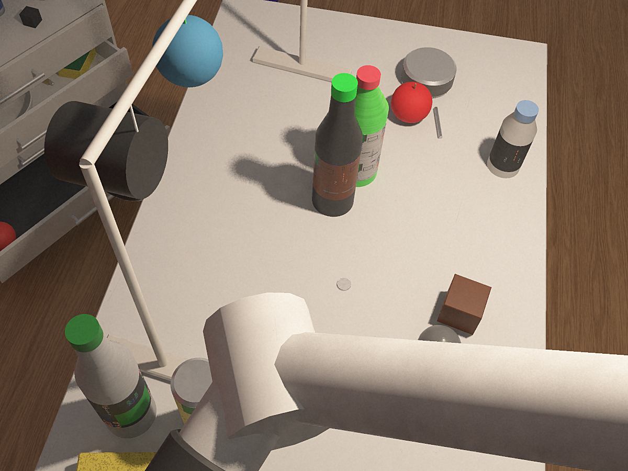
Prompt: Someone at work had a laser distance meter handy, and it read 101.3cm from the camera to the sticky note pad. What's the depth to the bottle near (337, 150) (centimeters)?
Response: 85.1

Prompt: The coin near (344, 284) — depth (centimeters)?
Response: 91

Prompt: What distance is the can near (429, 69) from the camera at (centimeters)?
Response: 108.6

